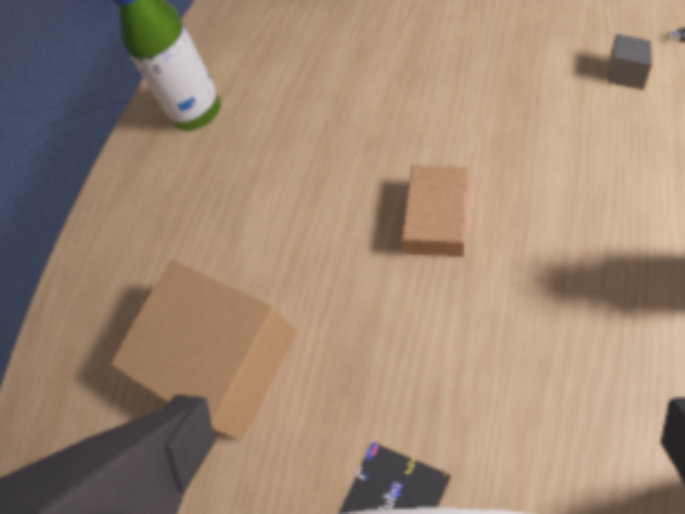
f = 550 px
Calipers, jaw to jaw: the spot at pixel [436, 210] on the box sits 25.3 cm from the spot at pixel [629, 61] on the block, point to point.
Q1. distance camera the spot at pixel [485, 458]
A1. 36.8 cm

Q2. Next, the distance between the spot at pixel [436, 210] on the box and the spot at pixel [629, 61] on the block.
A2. 25.3 cm

